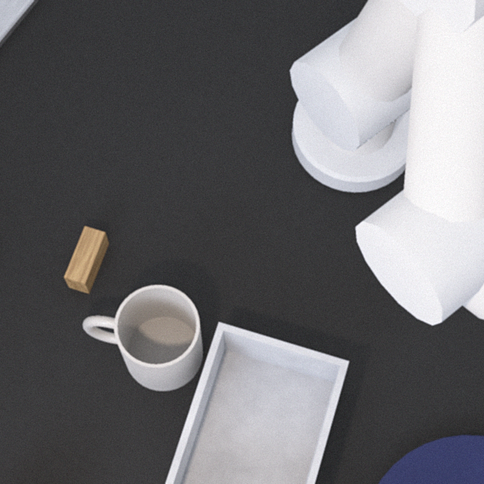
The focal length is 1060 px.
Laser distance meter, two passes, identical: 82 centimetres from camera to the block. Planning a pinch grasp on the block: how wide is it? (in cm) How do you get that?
Depth = 82.0 cm, as given
Endpoints: (73, 254), (99, 264)
Span in the image = sqrt((99 - 73)^2 + (264 - 254)^2) = 28 px
Real span = depth * span in the image / focal length = 82.0 * 28 / 1060 = 2.2 cm
